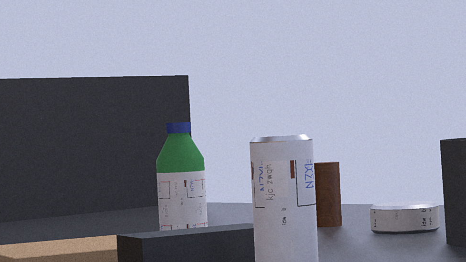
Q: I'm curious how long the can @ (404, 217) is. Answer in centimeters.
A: Approximately 8.3 centimeters.
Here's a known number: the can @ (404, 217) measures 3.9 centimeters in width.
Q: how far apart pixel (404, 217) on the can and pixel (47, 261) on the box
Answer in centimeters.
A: Approximately 50.6 centimeters.
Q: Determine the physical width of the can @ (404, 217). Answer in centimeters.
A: 3.9 centimeters.
